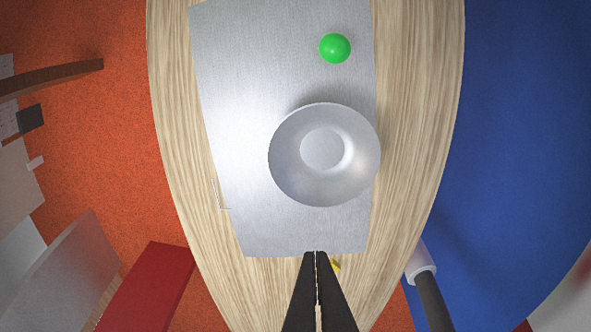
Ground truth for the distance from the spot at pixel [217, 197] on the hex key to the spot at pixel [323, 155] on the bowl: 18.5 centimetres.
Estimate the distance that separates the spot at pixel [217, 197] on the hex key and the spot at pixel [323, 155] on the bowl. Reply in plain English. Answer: The direct distance between the spot at pixel [217, 197] on the hex key and the spot at pixel [323, 155] on the bowl works out to 18.5 centimetres.
